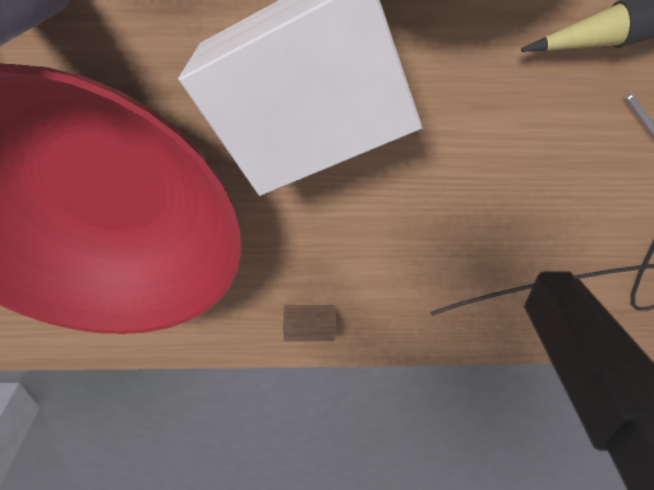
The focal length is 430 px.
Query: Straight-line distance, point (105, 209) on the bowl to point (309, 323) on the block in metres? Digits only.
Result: 0.146
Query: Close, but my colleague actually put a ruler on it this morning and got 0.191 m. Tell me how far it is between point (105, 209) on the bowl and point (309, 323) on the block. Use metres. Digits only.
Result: 0.191
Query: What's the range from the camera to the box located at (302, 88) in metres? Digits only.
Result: 0.211
